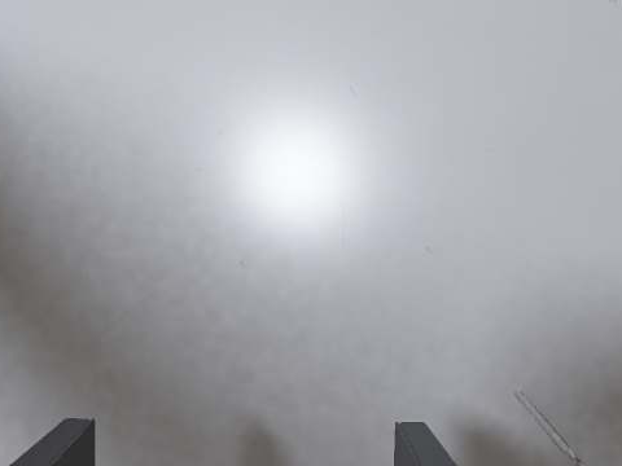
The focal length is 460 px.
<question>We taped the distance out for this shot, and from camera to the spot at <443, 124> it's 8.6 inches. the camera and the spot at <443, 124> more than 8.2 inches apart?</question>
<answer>Yes.</answer>
